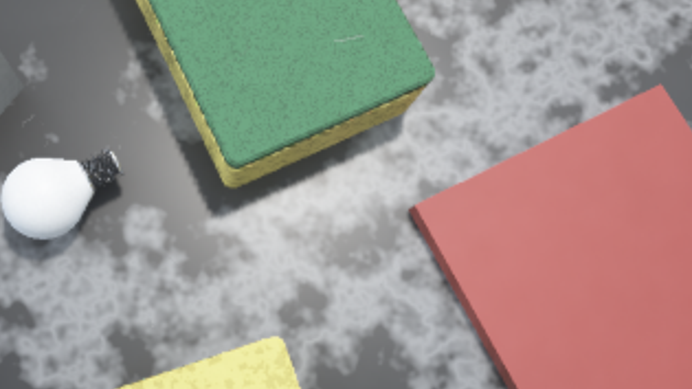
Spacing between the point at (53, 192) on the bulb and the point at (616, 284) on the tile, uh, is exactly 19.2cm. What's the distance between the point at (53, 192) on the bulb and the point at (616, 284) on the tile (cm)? 19.2 cm
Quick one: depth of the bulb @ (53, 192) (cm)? 19.8 cm
